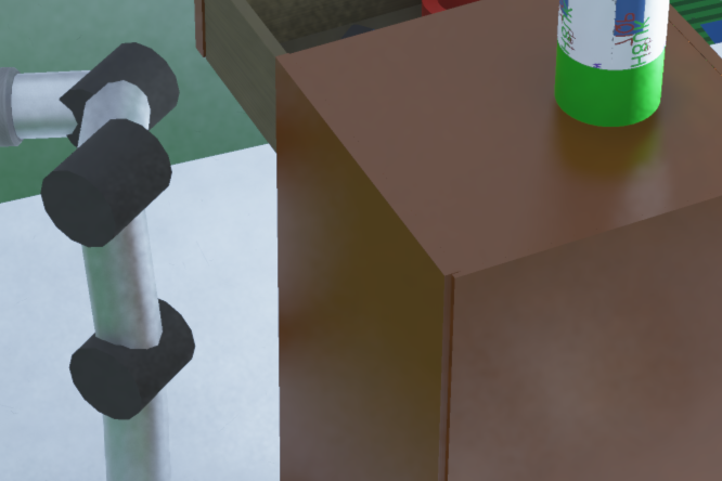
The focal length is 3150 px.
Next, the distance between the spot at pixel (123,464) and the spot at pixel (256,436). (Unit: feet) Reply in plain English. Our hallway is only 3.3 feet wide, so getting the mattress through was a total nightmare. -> Looks like 0.7 feet.
